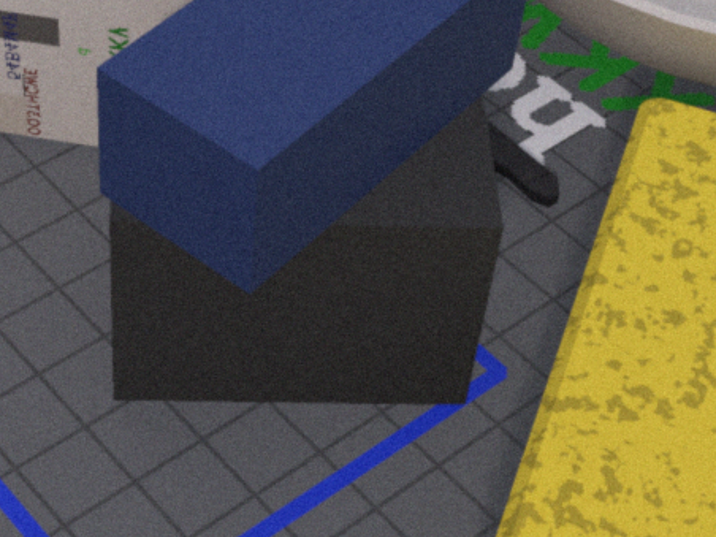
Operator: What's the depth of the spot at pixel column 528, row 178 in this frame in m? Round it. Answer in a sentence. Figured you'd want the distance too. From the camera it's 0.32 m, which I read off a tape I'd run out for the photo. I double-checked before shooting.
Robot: The camera is 0.32 m from the spot at pixel column 528, row 178.
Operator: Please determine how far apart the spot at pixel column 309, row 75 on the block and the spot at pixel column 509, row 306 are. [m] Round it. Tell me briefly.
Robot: 0.08 m
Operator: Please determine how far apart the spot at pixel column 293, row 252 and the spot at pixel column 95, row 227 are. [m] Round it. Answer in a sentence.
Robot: I get 0.07 m.
